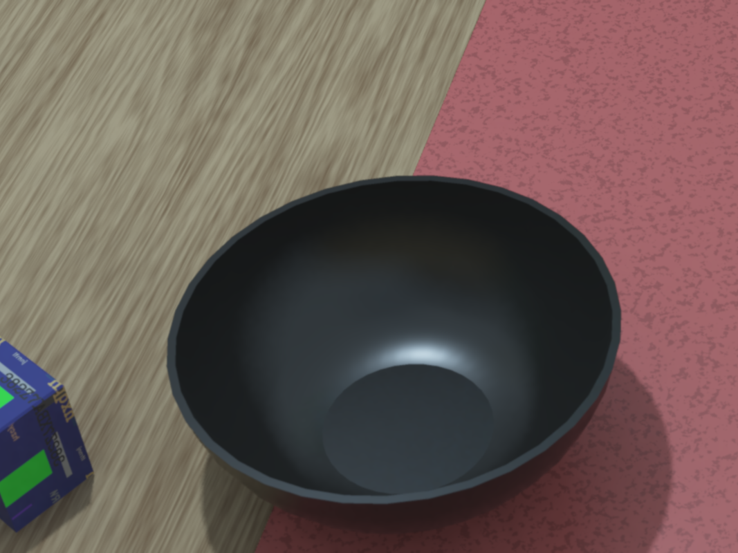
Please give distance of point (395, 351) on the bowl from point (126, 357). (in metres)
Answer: 0.106 metres
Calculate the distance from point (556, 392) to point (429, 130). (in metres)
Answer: 0.178 metres
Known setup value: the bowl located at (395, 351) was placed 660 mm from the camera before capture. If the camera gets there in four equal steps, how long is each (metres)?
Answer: 0.165 metres
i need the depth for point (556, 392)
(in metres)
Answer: 0.622 metres
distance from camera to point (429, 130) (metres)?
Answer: 0.757 metres
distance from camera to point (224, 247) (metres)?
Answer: 0.637 metres
